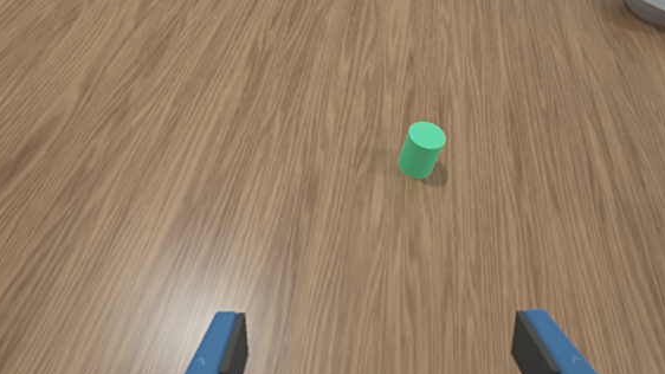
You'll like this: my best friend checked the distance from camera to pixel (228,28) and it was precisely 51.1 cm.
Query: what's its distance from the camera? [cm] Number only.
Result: 51.1
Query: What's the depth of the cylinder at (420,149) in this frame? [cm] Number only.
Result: 39.1
